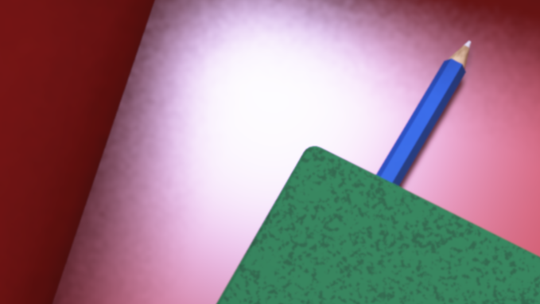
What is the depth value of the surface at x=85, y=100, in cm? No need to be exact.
32cm
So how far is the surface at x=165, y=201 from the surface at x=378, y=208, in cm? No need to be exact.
7cm
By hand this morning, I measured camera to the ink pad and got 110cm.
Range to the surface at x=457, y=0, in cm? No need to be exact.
39cm
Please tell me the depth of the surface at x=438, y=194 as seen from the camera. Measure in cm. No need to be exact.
36cm
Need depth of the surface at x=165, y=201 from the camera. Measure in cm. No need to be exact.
36cm
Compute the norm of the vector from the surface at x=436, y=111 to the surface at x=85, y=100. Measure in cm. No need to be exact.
11cm
